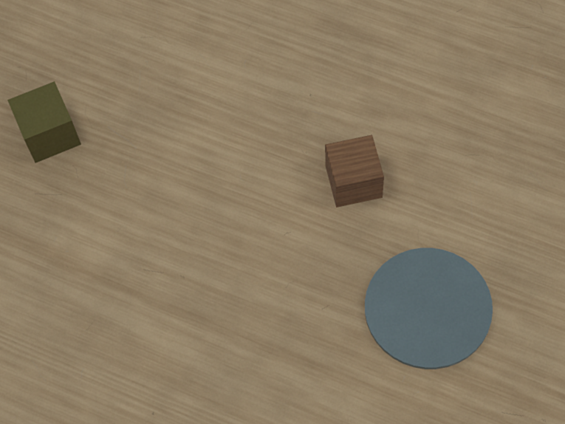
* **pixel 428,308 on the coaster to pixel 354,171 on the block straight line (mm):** 108
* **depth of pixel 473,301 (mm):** 852
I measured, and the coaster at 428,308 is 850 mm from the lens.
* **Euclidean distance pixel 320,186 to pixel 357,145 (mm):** 46
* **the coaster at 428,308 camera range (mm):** 850
